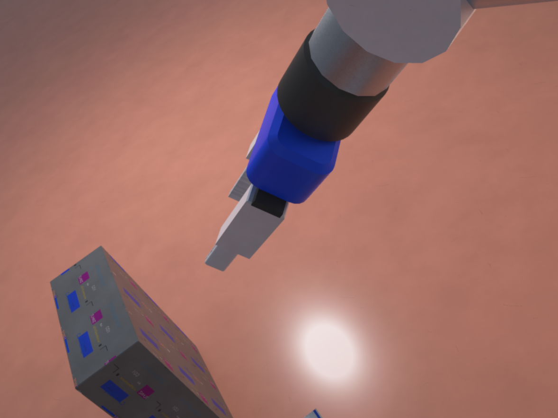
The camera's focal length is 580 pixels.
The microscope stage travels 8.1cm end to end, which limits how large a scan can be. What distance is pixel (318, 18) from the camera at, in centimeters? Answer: 123.8cm
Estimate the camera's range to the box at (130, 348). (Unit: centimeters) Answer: 48.2cm
